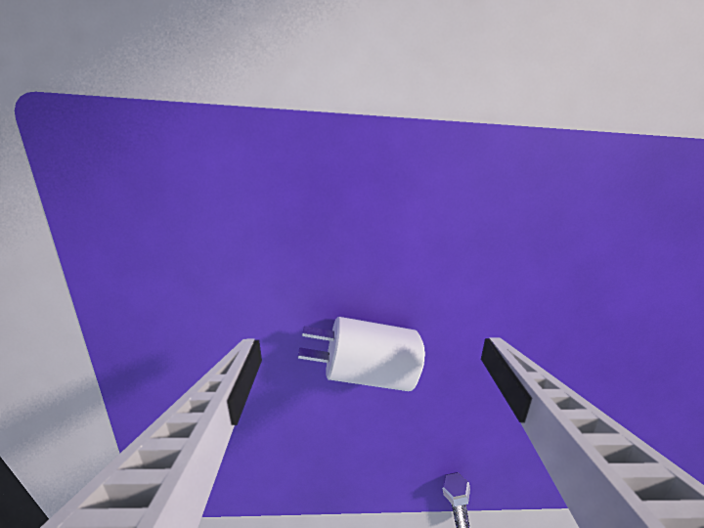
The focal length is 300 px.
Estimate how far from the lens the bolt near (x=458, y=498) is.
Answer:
approximately 19.3 centimeters
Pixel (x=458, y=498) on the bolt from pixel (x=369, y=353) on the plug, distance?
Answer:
approximately 13.6 centimeters
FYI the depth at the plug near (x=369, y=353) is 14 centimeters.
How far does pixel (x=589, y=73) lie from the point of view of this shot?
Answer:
approximately 12.6 centimeters
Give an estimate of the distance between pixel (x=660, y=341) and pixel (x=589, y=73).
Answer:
approximately 16 centimeters
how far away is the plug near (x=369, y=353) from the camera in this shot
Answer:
14 centimeters
